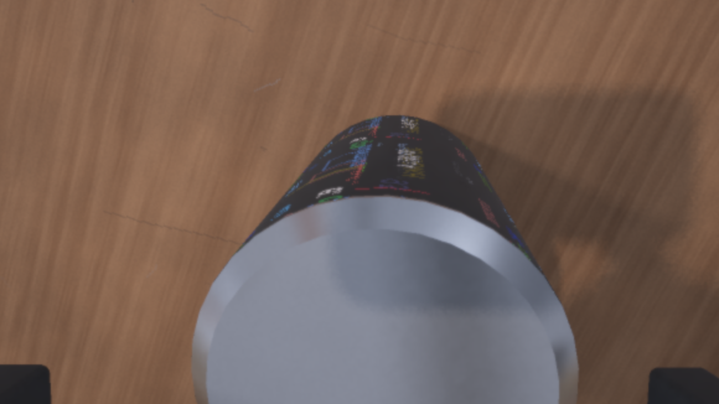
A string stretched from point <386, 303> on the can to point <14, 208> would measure 0.193m.
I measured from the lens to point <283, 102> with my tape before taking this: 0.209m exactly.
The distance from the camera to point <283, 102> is 0.209m.
